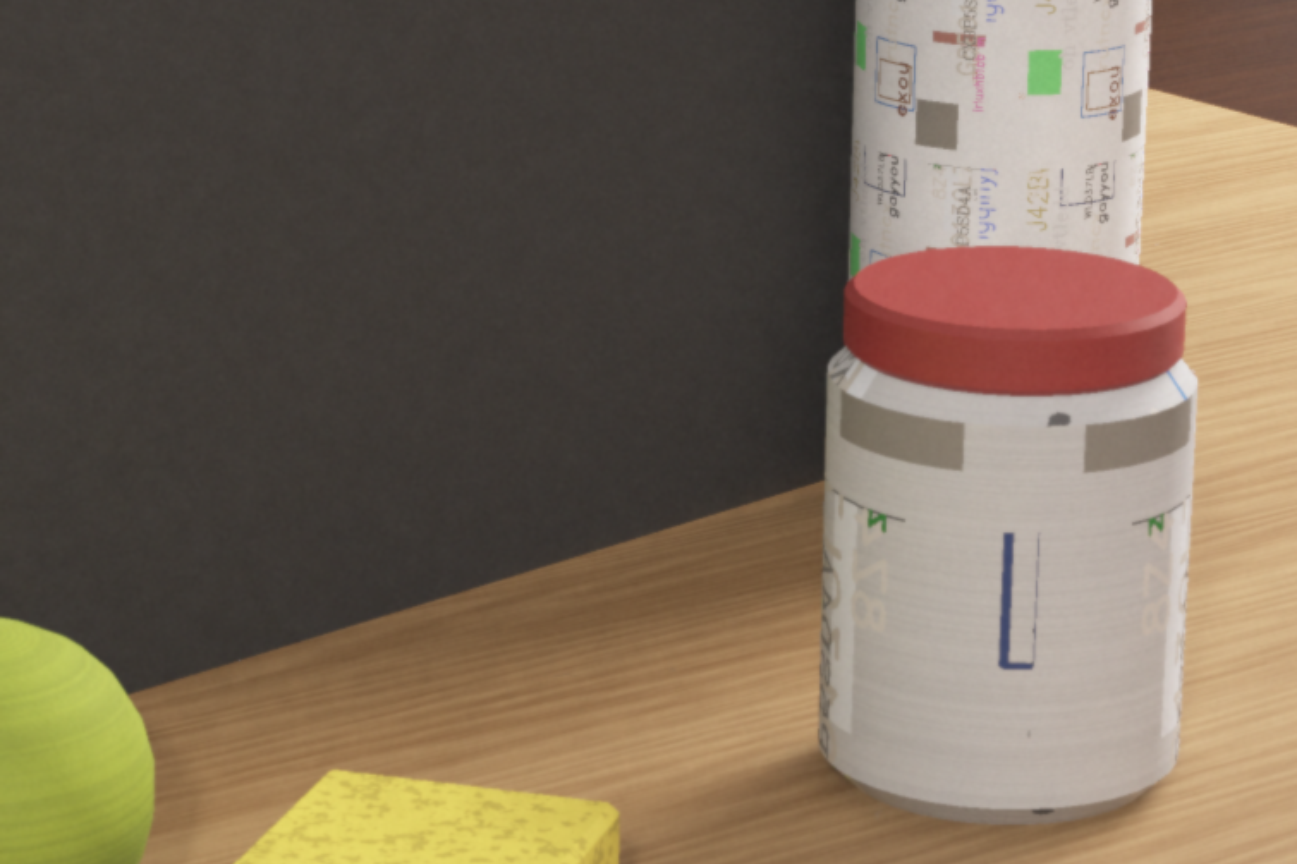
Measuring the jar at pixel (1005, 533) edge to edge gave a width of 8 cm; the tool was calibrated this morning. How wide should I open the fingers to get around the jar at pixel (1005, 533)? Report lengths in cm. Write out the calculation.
Physical size ≈ 8.0 cm (as stated)
No estimate is needed, so the answer is 8.0 cm.
